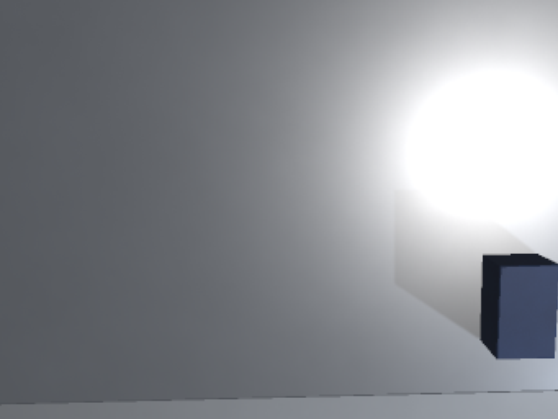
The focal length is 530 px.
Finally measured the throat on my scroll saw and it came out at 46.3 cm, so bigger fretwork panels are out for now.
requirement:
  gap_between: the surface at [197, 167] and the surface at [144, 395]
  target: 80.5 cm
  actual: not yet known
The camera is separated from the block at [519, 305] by 31 cm.
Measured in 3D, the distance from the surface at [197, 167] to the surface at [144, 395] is 16.8 cm.
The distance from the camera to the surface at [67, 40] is 34.8 cm.
